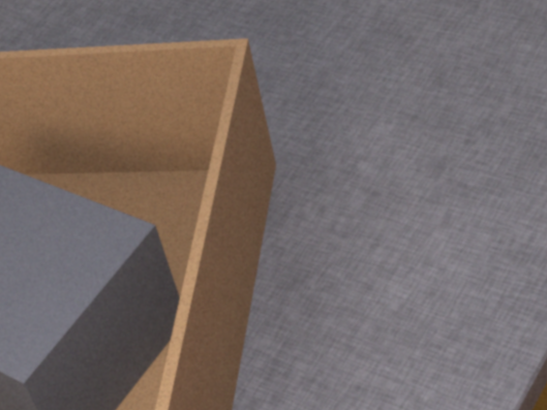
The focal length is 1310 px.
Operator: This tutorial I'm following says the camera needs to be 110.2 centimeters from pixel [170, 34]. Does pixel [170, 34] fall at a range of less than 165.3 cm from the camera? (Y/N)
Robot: Y.
